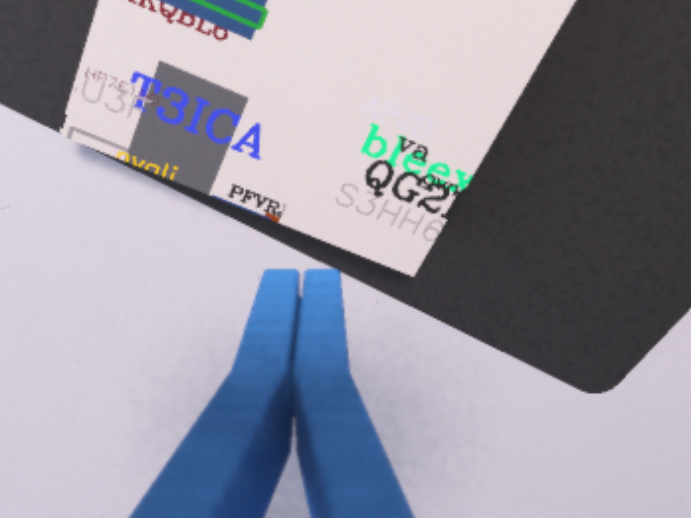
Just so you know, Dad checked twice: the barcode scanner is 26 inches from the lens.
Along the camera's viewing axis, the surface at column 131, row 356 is 12 inches out.
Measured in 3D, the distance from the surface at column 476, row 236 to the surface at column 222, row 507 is 8 inches.
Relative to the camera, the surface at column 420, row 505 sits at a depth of 14 inches.
